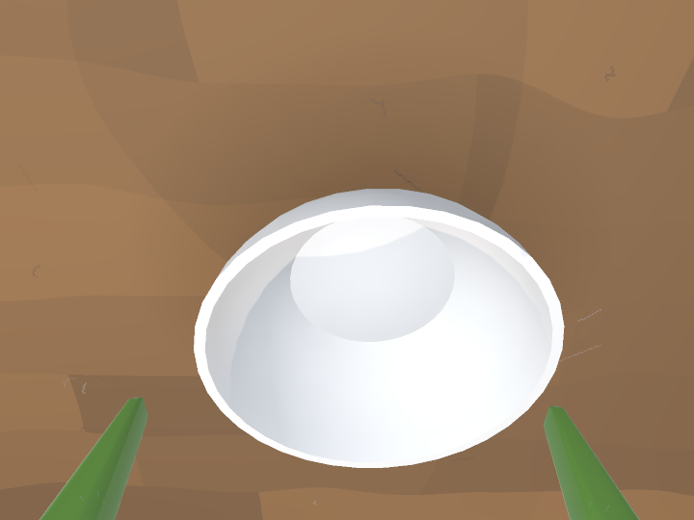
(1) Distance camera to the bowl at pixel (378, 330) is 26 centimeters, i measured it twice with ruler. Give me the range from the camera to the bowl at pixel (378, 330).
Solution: 26 centimeters
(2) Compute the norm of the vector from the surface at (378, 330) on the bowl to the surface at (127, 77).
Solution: About 14 centimeters
